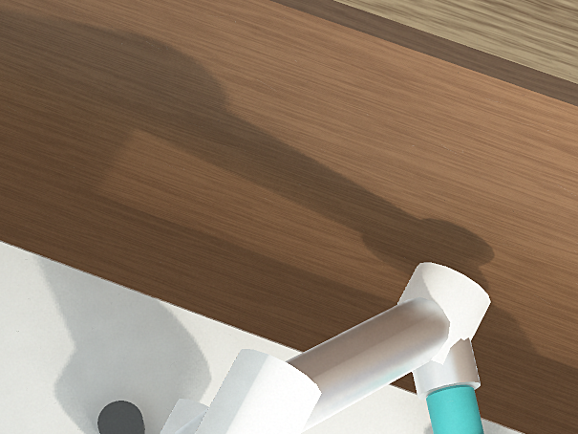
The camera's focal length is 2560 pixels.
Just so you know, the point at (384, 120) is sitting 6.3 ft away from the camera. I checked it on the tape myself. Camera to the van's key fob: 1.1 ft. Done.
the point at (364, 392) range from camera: 6.2 ft
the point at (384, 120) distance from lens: 6.3 ft
